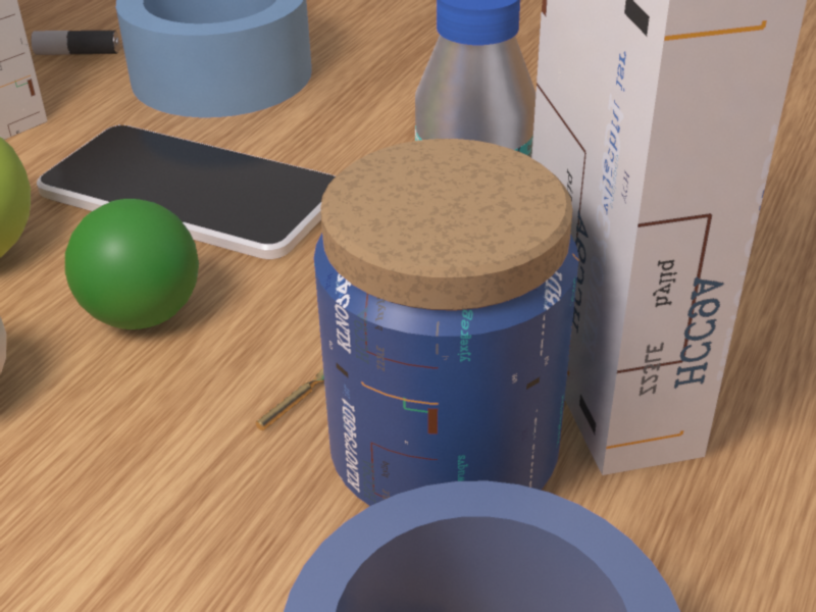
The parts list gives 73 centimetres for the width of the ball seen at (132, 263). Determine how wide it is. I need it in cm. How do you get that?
73 centimetres can't be right, so I'll go by the picture.
Depth ≈ 42.1 cm
Endpoints: (64, 264), (198, 264)
Span in the image = 198 - 64 = 134 px
Focal length ≈ 1070 px
True span = depth * span in the image / focal length = 42.1 * 134 / 1070 = 5.3 cm
